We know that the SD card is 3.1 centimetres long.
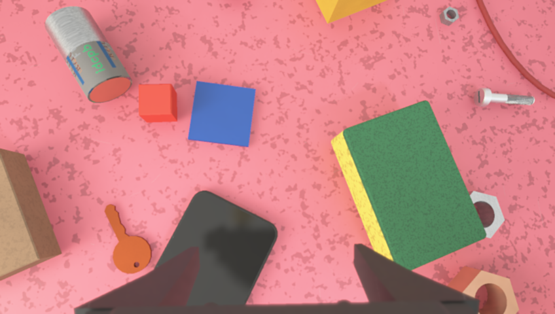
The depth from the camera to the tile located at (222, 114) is 27 centimetres.
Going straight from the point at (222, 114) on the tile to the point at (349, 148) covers 10 centimetres.
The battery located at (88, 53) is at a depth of 24 centimetres.
